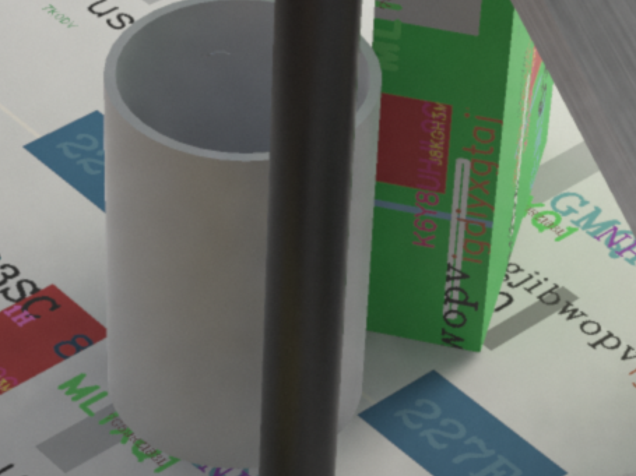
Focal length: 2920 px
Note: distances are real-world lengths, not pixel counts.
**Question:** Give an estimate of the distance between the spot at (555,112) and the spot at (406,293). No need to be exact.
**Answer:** 12 cm.

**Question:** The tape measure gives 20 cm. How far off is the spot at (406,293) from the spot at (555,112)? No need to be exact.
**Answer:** 20 cm.

